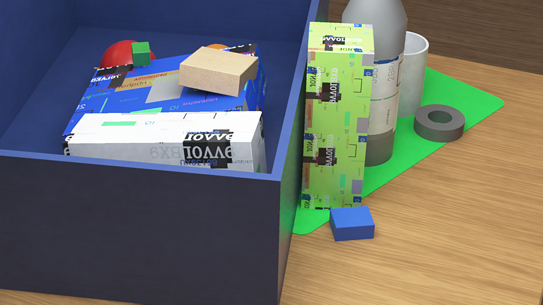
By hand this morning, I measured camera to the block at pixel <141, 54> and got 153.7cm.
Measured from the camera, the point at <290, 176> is 127.1cm away.
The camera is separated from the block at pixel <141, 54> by 153.7cm.
